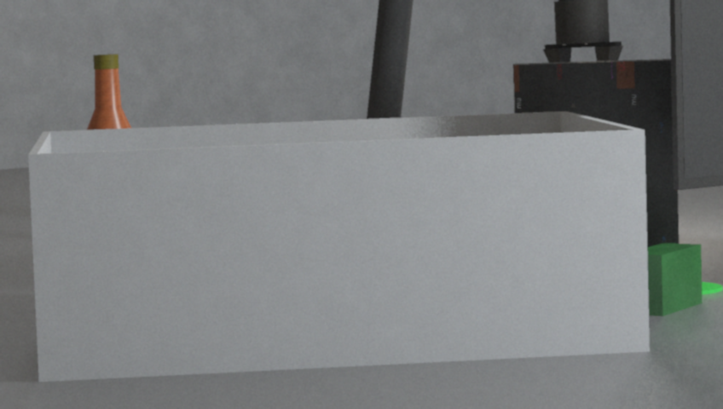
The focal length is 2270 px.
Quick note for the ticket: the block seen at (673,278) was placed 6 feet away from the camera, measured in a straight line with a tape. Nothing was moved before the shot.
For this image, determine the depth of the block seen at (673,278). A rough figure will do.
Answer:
6 feet
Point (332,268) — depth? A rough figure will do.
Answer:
5 feet
